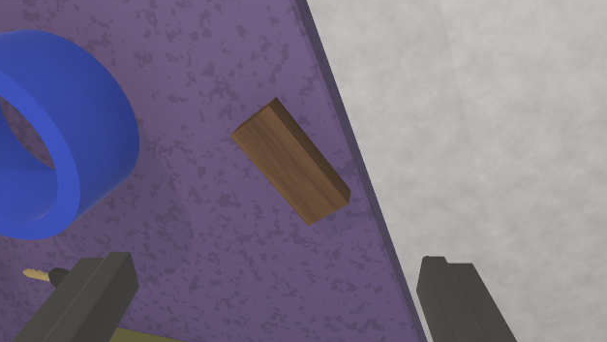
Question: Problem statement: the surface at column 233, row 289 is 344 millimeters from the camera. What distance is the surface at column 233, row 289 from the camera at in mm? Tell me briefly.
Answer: It's 344 millimeters away.

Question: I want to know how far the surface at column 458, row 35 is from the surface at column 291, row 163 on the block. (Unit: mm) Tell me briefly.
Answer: Straight line: 1008 millimeters.

